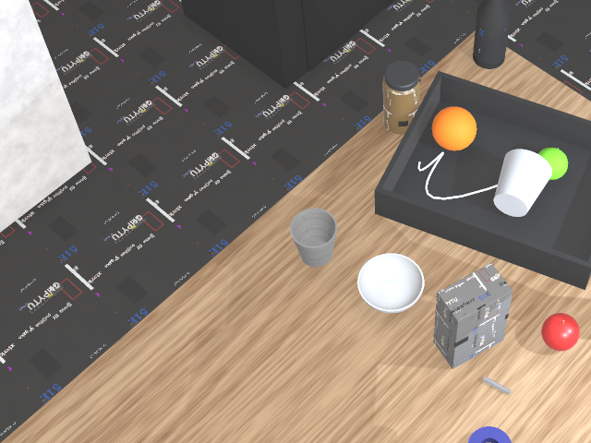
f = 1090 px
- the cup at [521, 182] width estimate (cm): 8
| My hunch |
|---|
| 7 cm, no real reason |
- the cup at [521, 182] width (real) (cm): 8
